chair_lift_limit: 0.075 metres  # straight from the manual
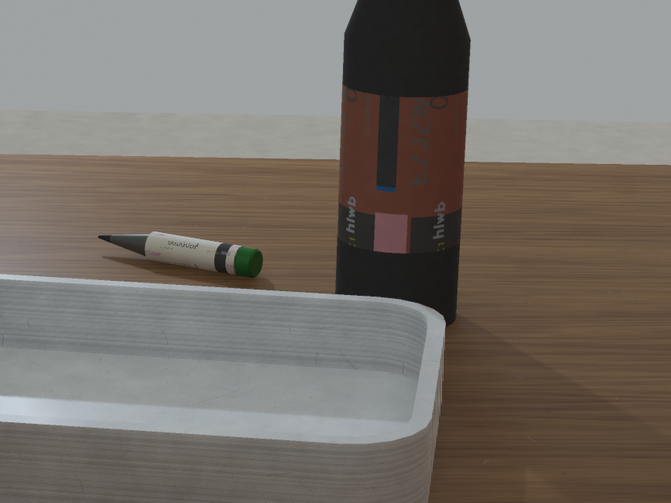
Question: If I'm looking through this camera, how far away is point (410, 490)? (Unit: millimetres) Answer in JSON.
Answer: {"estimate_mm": 730}

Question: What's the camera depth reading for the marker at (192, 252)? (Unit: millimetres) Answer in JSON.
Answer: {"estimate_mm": 1034}

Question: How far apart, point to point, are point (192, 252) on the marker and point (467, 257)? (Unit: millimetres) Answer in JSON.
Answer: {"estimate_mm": 153}

